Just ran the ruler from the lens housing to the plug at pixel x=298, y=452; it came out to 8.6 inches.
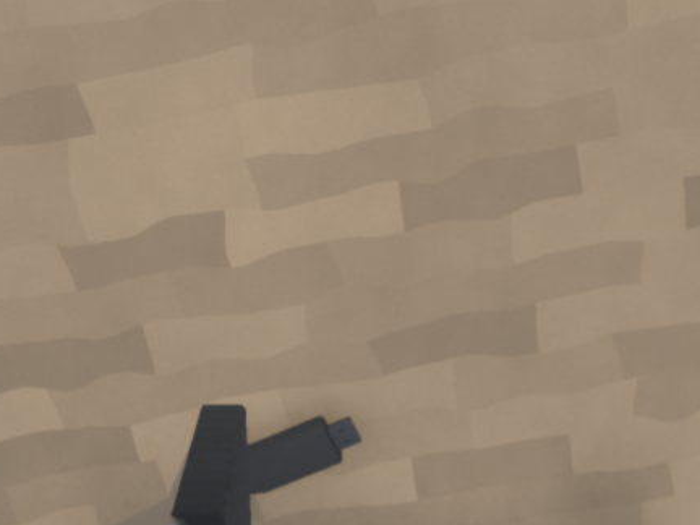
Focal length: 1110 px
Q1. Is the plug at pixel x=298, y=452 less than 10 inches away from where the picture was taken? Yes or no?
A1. Yes

